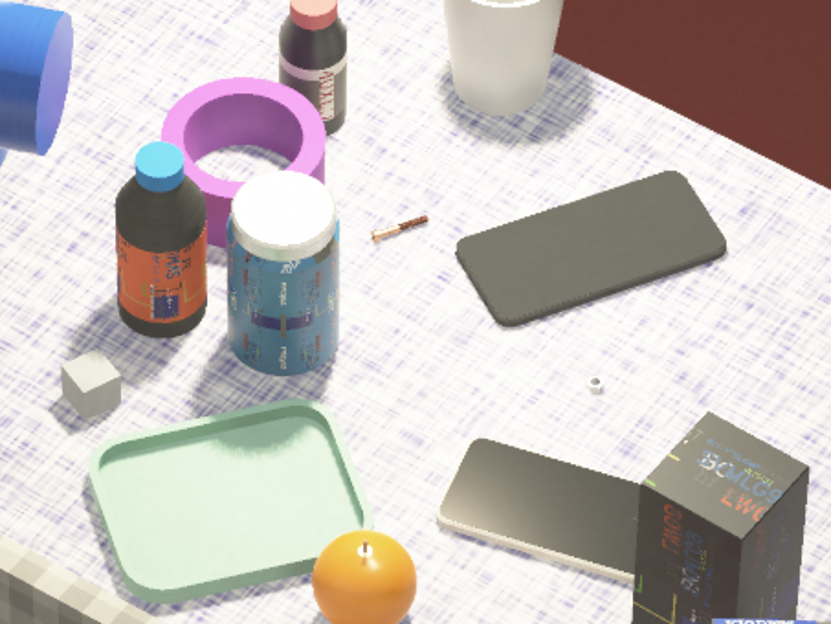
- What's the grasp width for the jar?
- 0.07m
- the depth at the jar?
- The camera is 4.32m from the jar.
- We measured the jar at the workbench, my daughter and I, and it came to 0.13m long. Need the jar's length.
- From what you told me, 0.13m.
